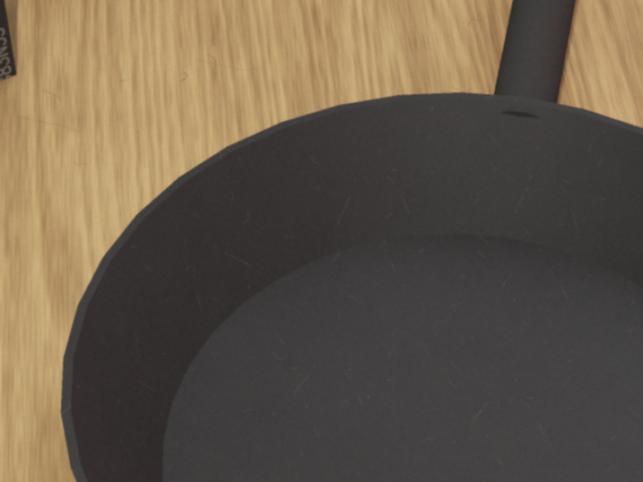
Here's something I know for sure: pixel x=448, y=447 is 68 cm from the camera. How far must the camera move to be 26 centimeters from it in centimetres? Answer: That would be 42 centimeters.
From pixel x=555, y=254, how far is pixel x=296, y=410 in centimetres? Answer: I get 11.8 centimeters.
